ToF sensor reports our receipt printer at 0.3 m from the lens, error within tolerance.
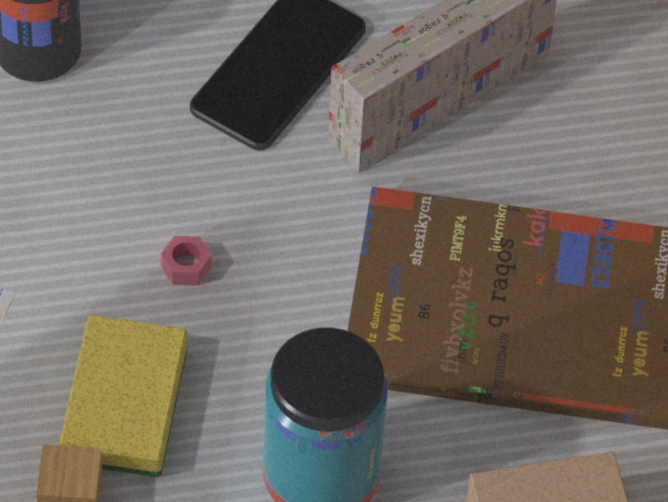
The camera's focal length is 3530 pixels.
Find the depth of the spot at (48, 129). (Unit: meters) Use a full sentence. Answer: Along the camera's viewing axis, the spot at (48, 129) is 2.6 m out.
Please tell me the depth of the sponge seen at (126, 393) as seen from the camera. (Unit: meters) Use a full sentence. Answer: The sponge seen at (126, 393) has a depth from the camera of 2.5 m.
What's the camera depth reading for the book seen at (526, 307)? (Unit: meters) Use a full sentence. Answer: The range from the camera to the book seen at (526, 307) is 2.6 m.
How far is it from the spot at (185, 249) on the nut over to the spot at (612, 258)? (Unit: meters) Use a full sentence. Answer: Taking depth into account, the spot at (185, 249) on the nut and the spot at (612, 258) are 0.3 m apart.
